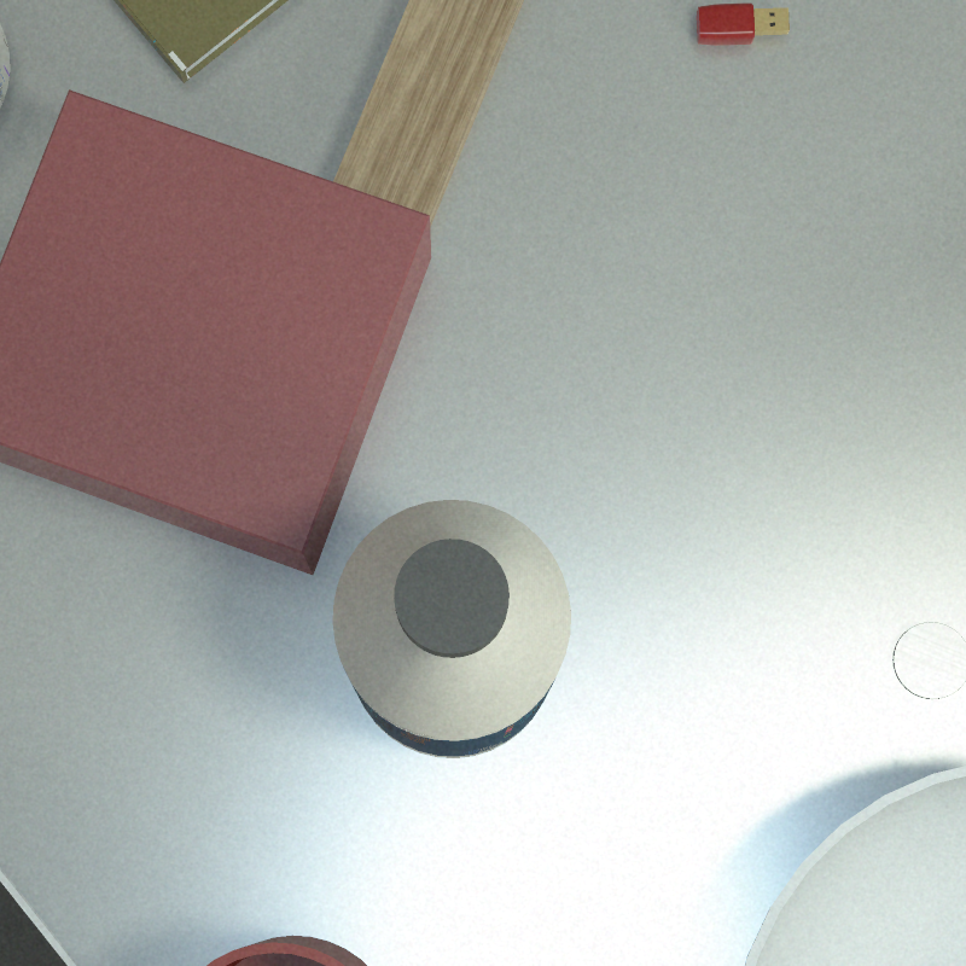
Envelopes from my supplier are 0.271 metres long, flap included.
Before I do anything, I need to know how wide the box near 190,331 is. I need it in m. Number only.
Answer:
0.128
